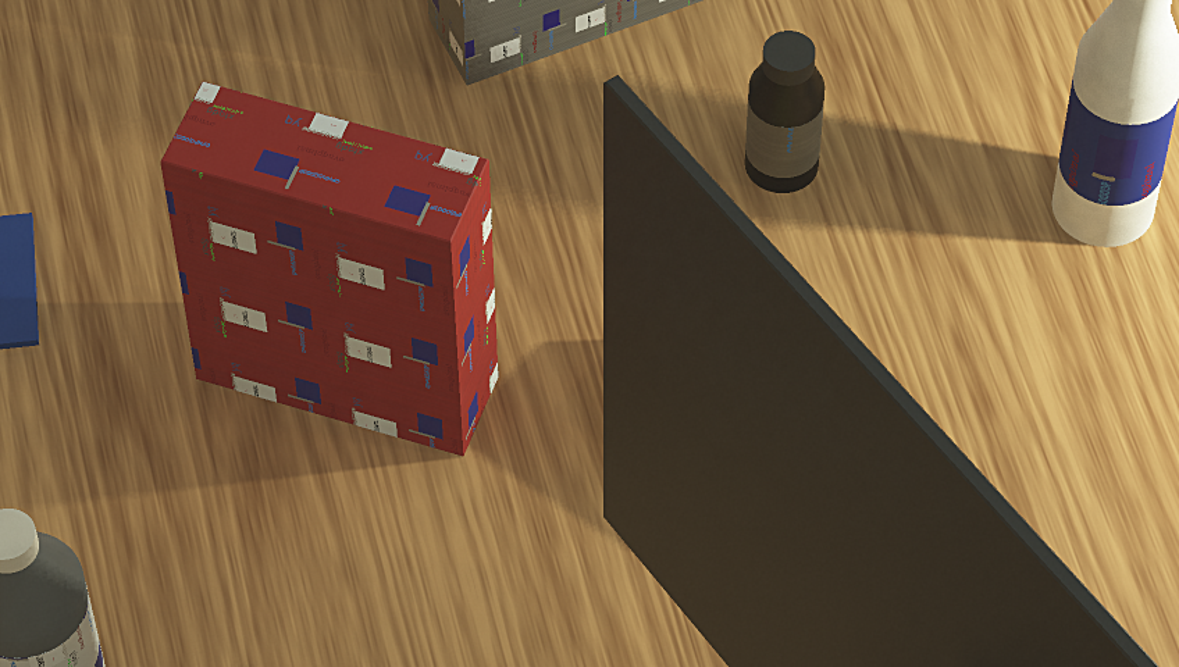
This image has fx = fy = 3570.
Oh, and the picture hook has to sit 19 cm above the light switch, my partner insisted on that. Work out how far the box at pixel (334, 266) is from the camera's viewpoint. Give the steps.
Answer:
True size ~ 18.3 cm
Endpoints: (172, 224), (494, 312)
Size in pixels = sqrt((494 - 172)**2 + (312 - 224)**2) = 334 px
Distance from the camera = focal length * true size / size in pixels = 3570 * 18.3 / 334 = 195.6 cm
